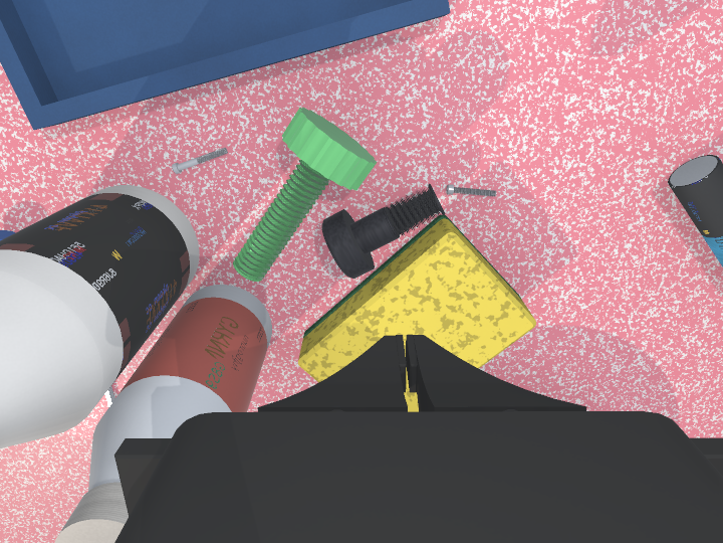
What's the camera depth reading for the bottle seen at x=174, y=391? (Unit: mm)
Approx. 176 mm.
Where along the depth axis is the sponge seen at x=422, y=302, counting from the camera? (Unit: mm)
Approx. 227 mm.
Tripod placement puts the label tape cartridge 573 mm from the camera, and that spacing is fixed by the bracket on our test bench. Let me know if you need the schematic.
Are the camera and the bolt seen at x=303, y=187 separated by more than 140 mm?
Yes.
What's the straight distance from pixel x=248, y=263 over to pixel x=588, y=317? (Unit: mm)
Approx. 174 mm.
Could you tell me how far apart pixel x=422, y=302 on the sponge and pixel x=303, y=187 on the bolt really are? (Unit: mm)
Approx. 72 mm.
